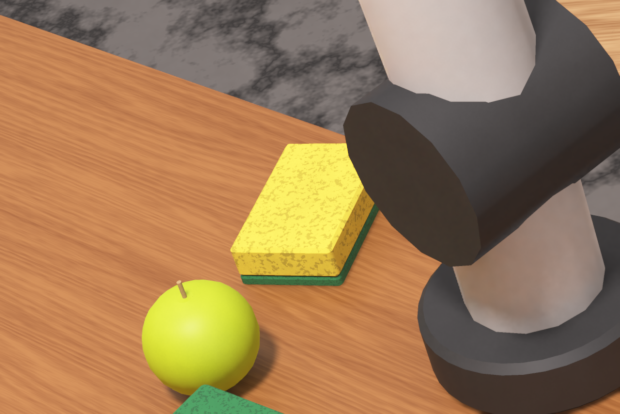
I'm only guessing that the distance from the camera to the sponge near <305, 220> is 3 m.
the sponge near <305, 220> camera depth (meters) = 1.47
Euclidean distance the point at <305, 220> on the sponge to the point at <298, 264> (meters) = 0.03
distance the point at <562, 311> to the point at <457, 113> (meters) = 0.13
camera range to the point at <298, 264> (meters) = 1.46
